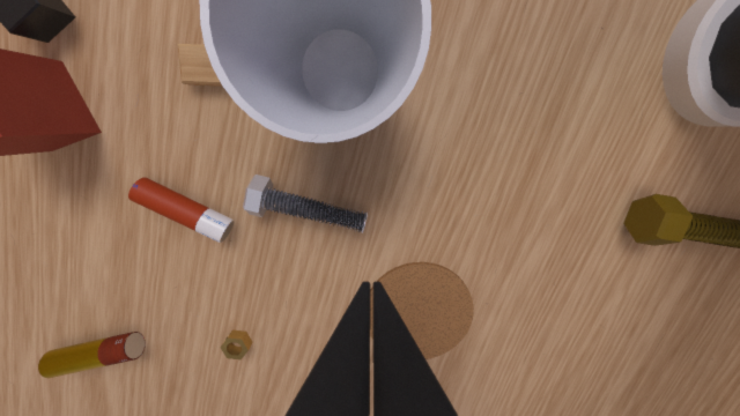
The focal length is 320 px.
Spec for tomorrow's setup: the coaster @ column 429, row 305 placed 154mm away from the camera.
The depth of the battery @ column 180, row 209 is 212mm.
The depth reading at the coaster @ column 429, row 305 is 248mm.
